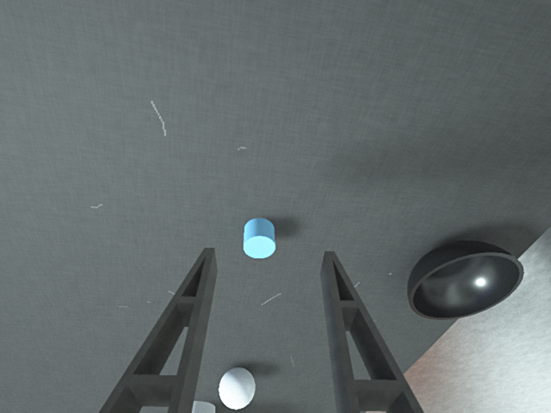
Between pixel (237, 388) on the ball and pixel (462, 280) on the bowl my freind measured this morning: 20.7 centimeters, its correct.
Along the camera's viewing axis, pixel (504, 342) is 161.8 centimeters out.
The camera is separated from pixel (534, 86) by 13.9 centimeters.
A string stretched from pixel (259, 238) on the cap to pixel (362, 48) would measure 10.3 centimeters.
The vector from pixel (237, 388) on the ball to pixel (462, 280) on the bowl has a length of 20.7 centimeters.
